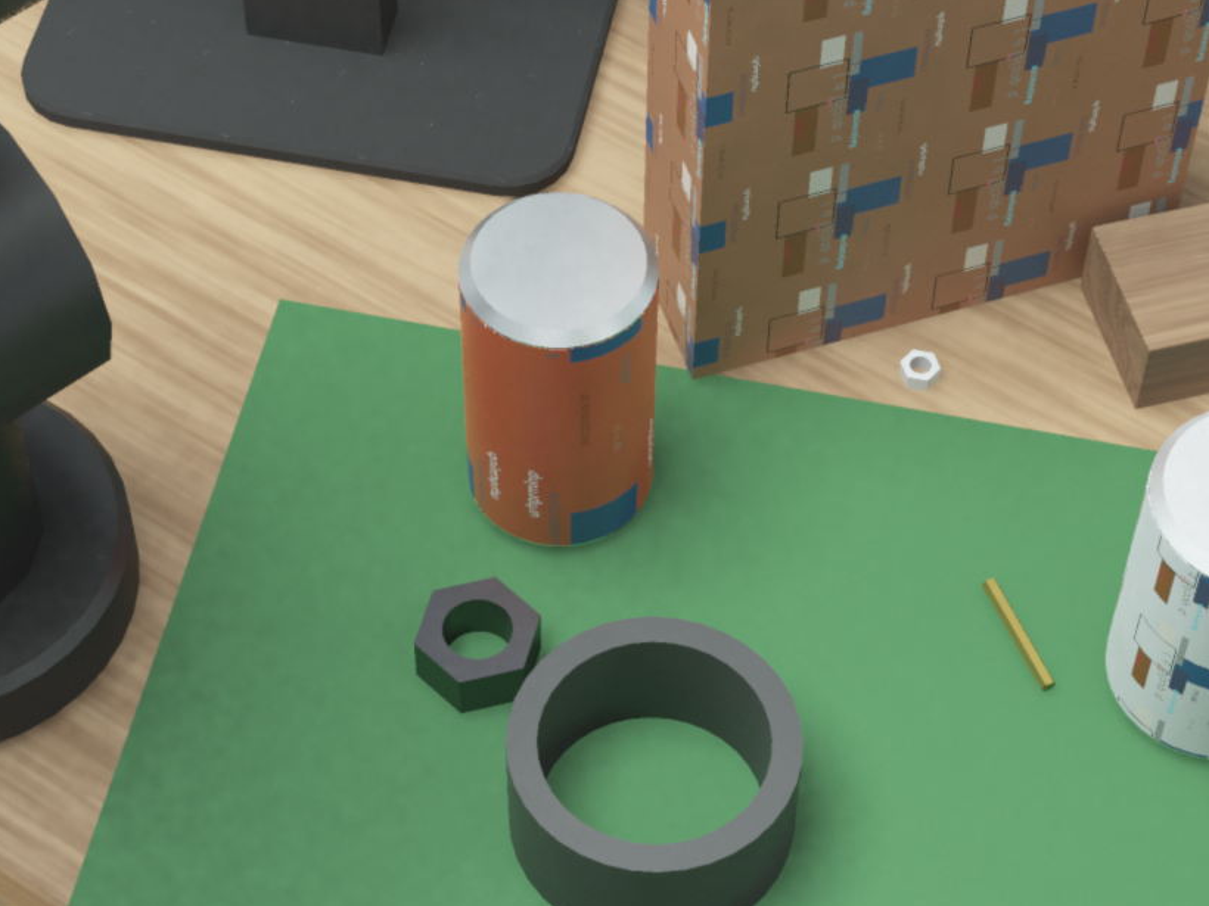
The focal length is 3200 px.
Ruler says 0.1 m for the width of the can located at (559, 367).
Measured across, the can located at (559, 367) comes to 0.1 m.
